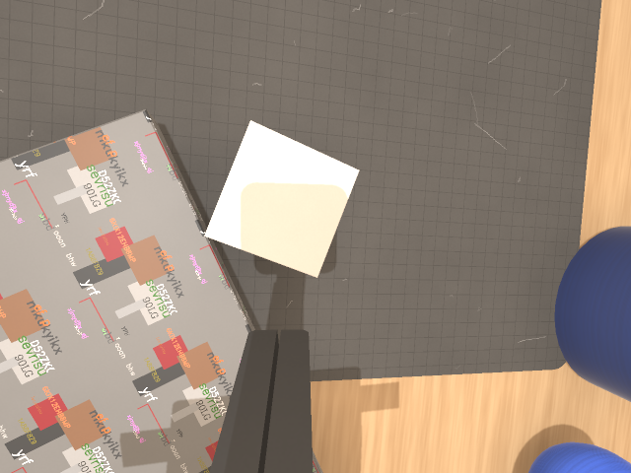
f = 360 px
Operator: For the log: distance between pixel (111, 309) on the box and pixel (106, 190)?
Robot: around 5 cm
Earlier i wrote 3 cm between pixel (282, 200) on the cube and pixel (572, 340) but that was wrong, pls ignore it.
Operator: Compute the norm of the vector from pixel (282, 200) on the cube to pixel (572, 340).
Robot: around 21 cm
